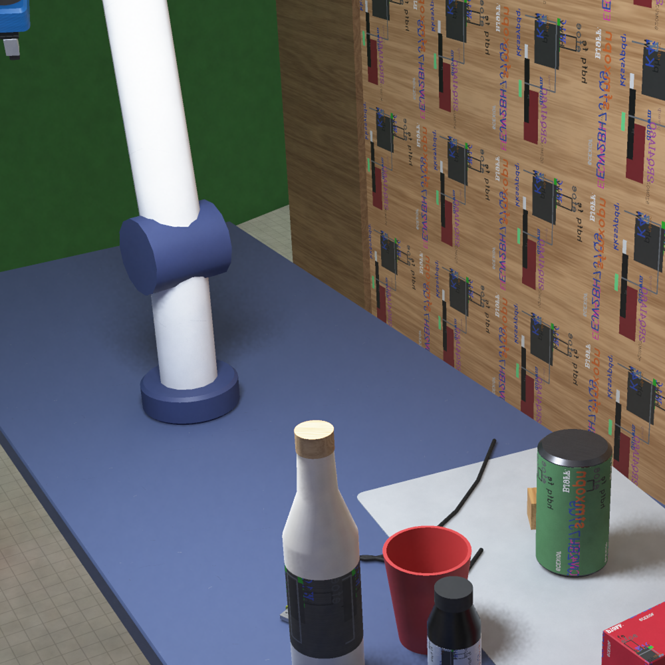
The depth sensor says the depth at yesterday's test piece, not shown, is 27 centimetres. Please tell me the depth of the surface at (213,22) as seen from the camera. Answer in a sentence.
The z-distance from the camera to the surface at (213,22) is 438.3 centimetres.
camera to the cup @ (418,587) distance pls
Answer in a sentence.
The cup @ (418,587) sits 108.3 centimetres from the camera.
